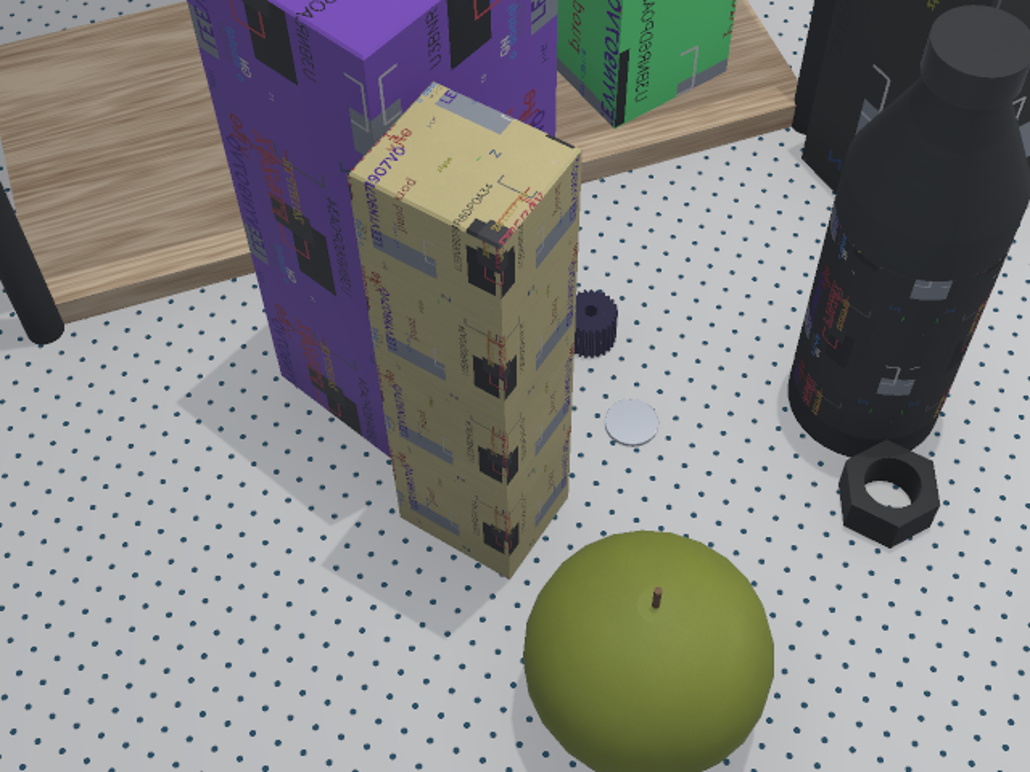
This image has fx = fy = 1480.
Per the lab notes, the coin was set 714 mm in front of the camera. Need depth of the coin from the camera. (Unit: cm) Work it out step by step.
Depth = 71.4 cm (given)
Answer: 71.4 cm
